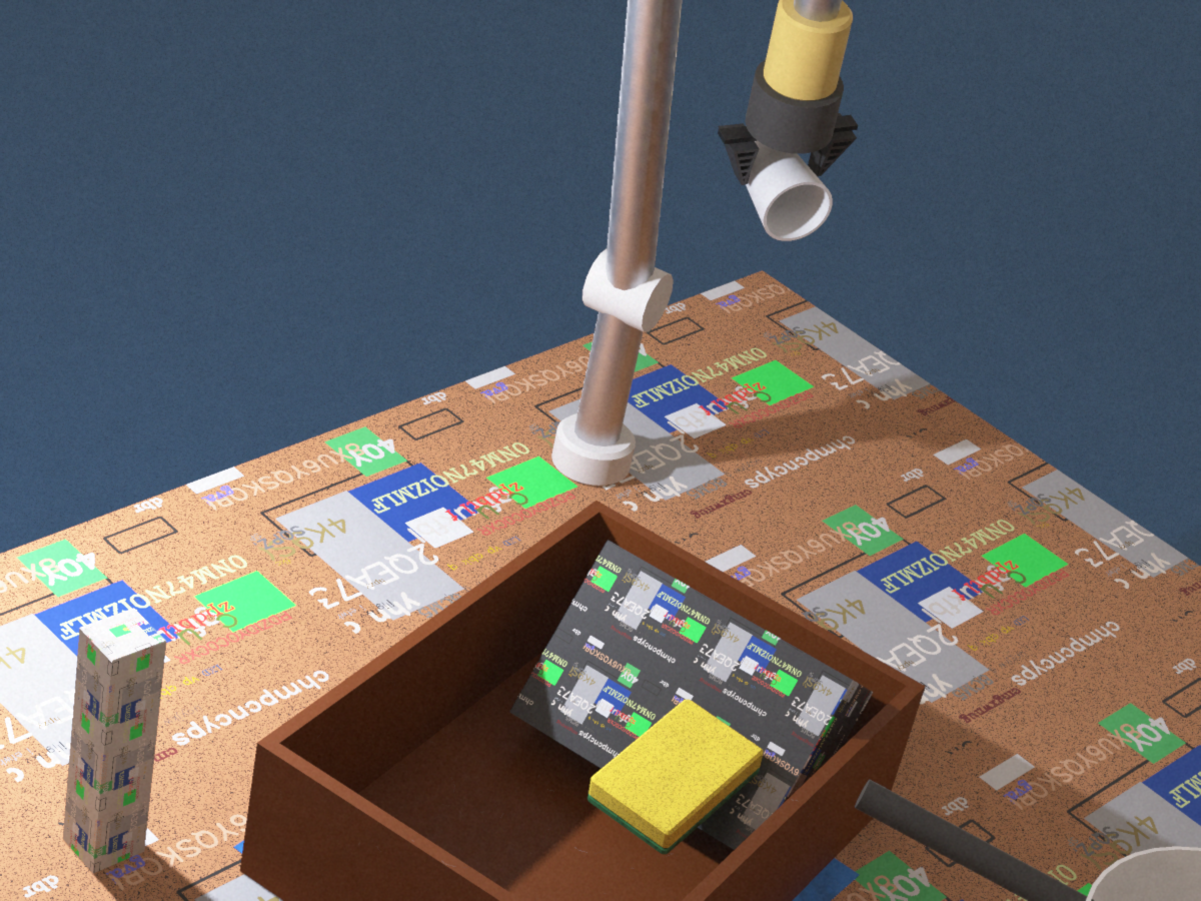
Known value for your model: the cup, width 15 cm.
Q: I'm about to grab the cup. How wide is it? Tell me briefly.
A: 15 cm
